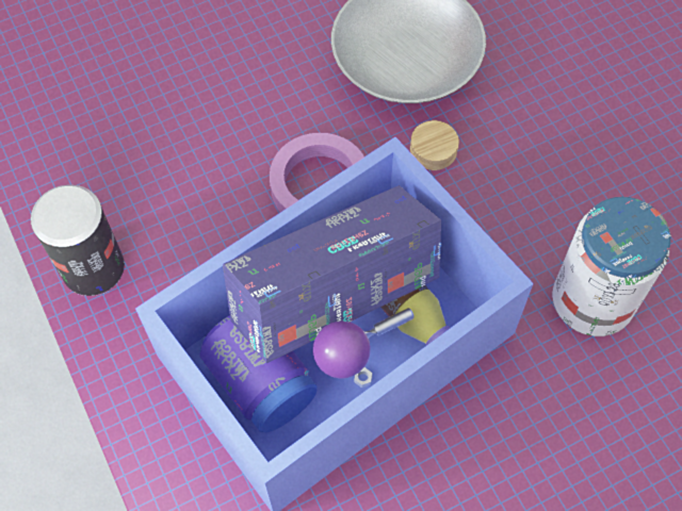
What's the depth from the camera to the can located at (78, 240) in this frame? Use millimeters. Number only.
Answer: 963
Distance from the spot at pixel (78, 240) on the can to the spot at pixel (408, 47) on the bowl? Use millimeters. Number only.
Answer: 463
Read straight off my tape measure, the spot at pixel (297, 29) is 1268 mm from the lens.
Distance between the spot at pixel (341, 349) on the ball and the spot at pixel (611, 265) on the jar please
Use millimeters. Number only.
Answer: 260
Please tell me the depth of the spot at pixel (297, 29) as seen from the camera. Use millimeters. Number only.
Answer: 1268
